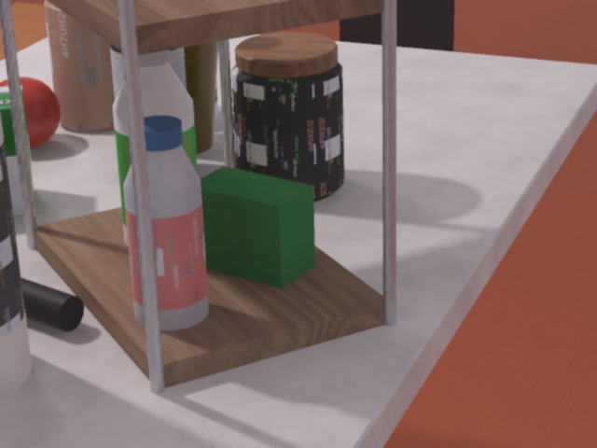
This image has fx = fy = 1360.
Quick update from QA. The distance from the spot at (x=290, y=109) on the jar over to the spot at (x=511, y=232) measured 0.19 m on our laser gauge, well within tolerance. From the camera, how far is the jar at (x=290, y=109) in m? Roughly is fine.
1
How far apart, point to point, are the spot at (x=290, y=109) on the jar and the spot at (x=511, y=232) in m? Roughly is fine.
0.19
